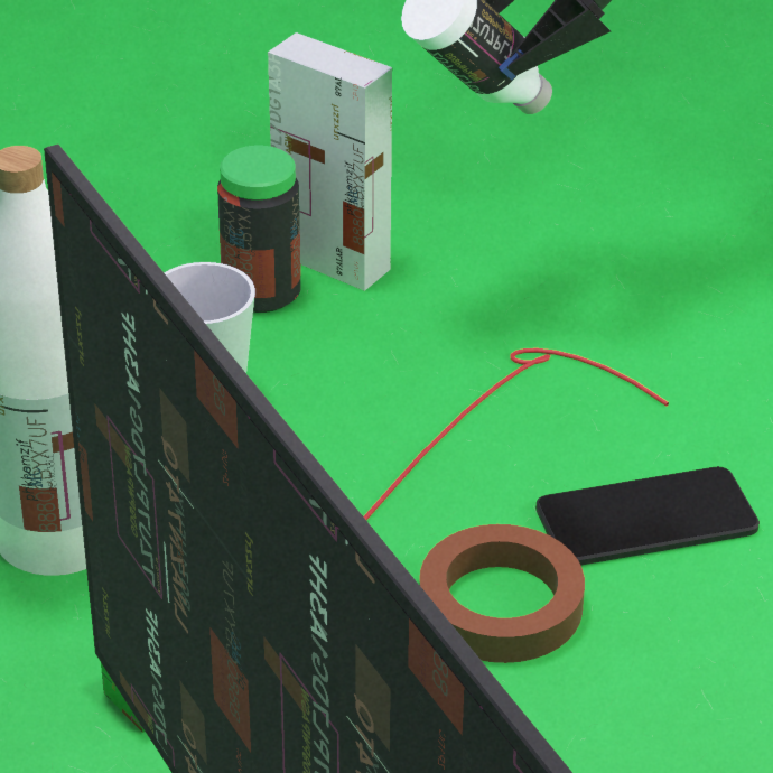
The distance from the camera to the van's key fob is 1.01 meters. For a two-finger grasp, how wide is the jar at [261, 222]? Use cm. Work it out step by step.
Depth ≈ 179.3 cm
Endpoints: (219, 230), (299, 227)
Size in the image = √((299 - 219)² + (230 - 227)²) = 80 px
Focal length ≈ 2320 px
Physical size = depth × size in the image / focal length = 179.3 × 80 / 2320 = 6.2 cm
